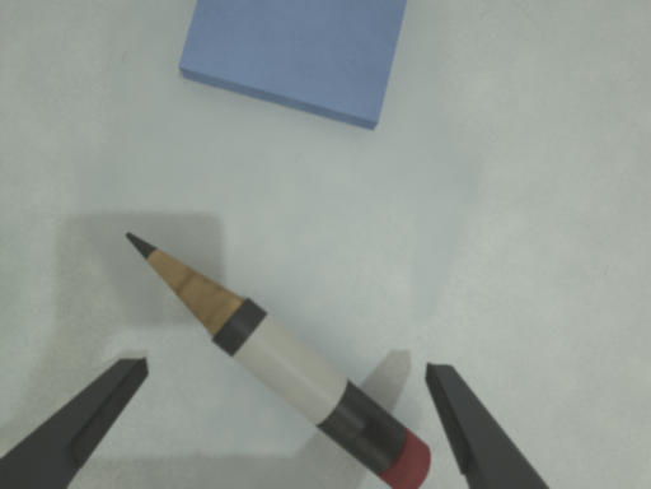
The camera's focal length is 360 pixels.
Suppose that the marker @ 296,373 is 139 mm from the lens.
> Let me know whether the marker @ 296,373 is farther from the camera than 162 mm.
No.
